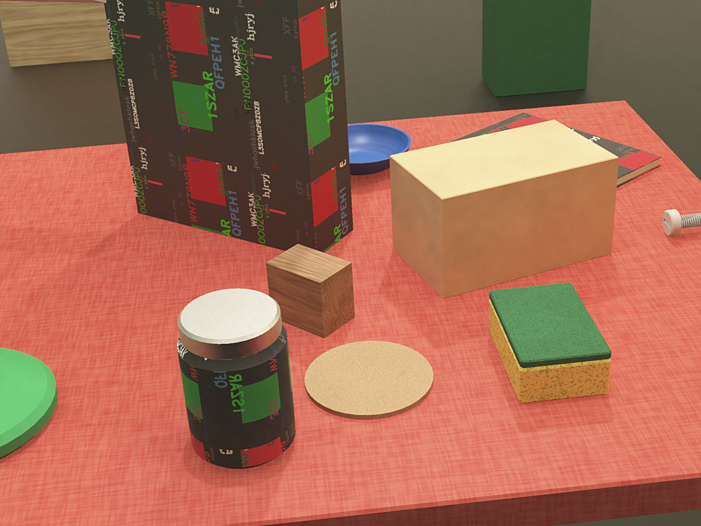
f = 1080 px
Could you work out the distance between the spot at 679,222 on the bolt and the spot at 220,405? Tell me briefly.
approx 46.2 centimeters

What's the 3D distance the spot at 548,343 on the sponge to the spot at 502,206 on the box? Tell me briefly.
Close to 14.9 centimeters.

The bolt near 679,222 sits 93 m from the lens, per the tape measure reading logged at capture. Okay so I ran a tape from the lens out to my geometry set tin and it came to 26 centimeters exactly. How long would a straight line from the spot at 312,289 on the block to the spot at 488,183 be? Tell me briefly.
16.2 centimeters or so.

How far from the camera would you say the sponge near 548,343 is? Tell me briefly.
It's about 73.9 centimeters away.

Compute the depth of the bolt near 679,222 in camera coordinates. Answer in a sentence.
It looks closer to 92.6 centimeters, so I'd double-check that 93 m.

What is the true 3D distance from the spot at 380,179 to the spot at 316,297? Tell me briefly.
The distance is about 29 centimeters.

